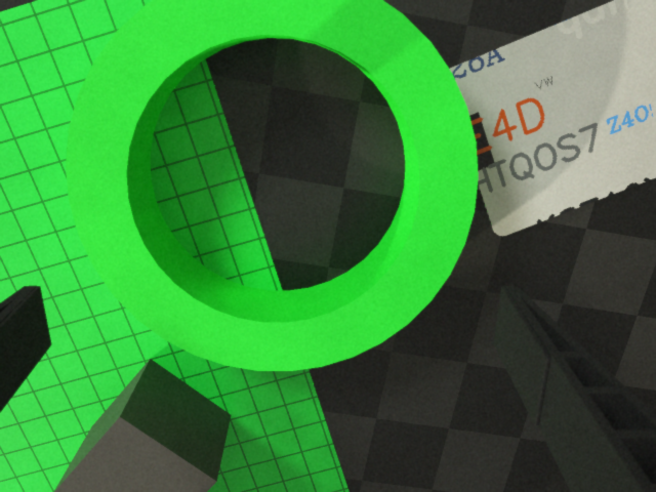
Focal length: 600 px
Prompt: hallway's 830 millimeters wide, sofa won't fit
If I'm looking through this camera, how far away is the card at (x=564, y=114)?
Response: 176 millimeters

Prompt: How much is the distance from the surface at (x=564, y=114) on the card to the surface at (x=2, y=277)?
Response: 177 millimeters

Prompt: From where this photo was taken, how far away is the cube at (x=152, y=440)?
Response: 166 millimeters

